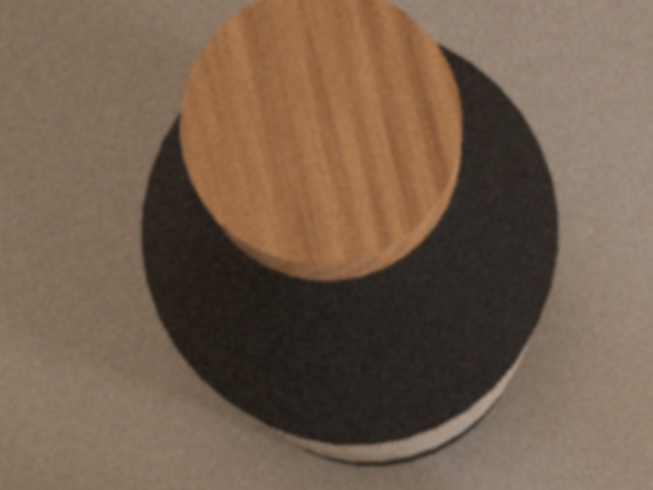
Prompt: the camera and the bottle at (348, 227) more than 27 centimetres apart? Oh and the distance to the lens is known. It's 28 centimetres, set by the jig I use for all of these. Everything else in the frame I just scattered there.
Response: Yes

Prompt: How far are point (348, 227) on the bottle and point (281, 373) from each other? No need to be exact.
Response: 8 centimetres

